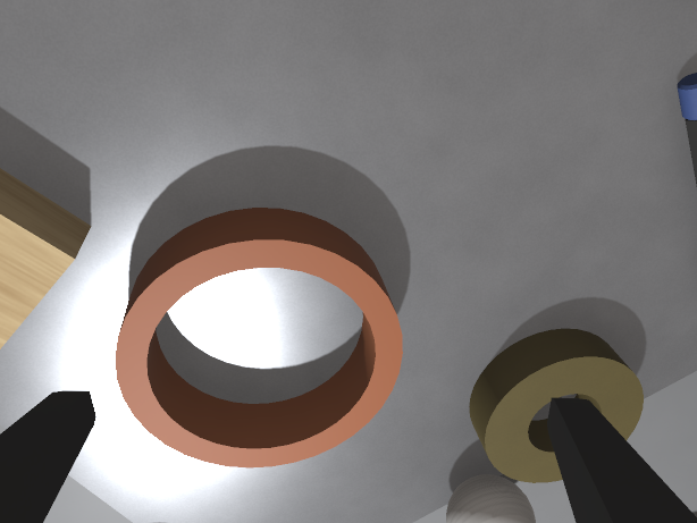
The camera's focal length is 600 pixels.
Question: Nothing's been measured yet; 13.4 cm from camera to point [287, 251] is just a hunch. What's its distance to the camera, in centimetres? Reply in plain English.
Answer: Point [287, 251] has a depth from the camera of 18.3 cm.

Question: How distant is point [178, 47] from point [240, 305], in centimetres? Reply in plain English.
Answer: Measured point to point, point [240, 305] and point [178, 47] are 9 cm apart.

